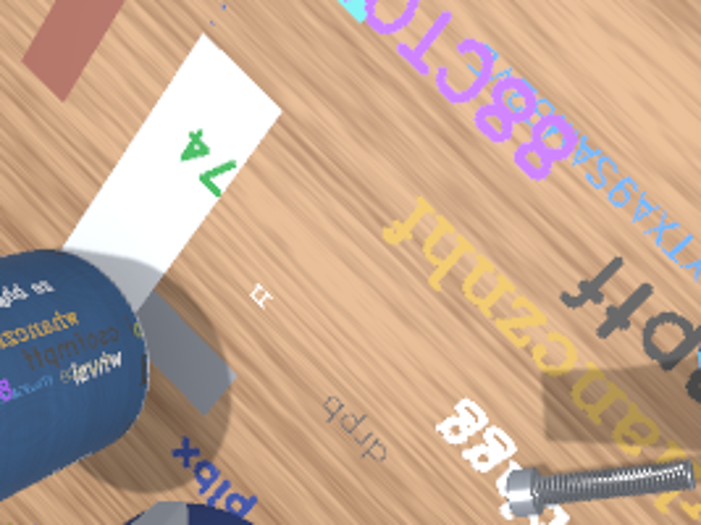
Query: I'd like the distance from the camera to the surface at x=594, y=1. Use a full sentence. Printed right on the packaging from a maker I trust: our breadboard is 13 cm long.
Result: Seen from the camera, the surface at x=594, y=1 lies at a depth of 21.9 cm.
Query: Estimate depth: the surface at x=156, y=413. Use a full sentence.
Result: The distance from the camera to the surface at x=156, y=413 is 29.5 cm.
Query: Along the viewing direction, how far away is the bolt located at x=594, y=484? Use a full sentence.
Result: The depth of the bolt located at x=594, y=484 is 22.8 cm.
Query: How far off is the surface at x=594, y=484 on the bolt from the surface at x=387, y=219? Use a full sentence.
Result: Measured in 3D, the distance from the surface at x=594, y=484 on the bolt to the surface at x=387, y=219 is 8.9 cm.
